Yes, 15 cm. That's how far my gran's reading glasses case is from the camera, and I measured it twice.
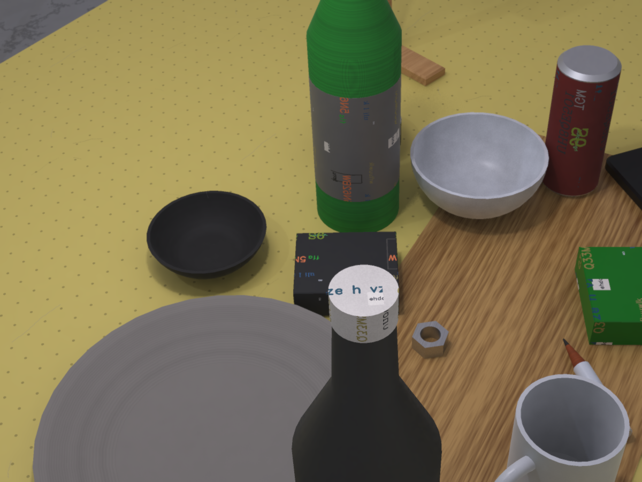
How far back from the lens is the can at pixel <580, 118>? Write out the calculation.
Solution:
Physical span ≈ 13.9 cm
Edges: (563, 195), (593, 45)
Span in pixels = √((593 - 563)² + (195 - 45)²) = 153 px
Focal length ≈ 970 px
Distance from the camera = focal length · physical span / span in pixels = 970 · 13.9 / 153 = 88.1 cm
